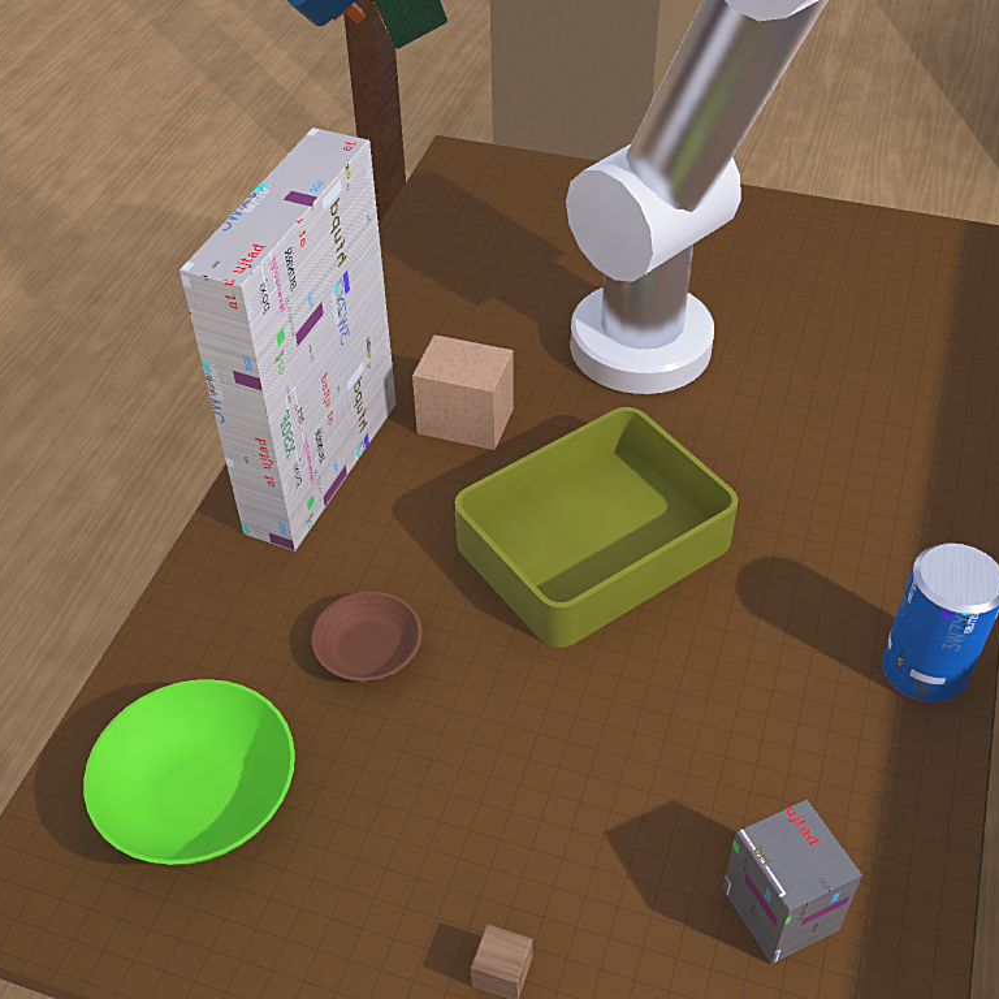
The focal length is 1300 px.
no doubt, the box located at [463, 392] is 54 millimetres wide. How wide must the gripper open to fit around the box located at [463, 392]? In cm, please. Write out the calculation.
Actual size ≈ 5.4 cm (as stated)
No estimate is needed, so the answer is 5.4 cm.
